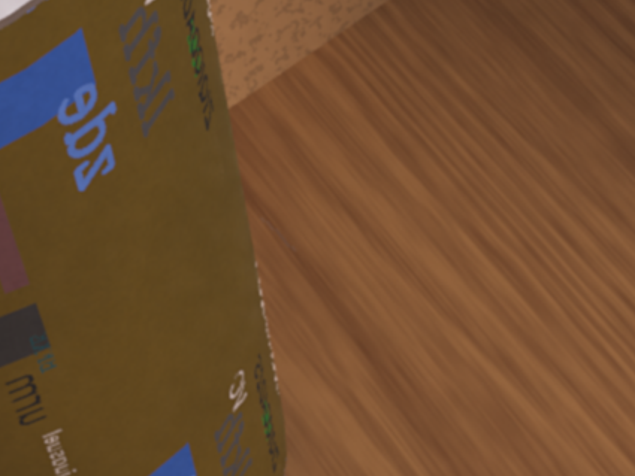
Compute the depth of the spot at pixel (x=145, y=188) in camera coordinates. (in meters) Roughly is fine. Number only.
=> 0.19
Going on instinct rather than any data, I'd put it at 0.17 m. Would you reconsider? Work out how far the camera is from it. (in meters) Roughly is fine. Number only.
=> 0.19
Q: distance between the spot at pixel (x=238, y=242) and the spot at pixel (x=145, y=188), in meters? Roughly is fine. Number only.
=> 0.03
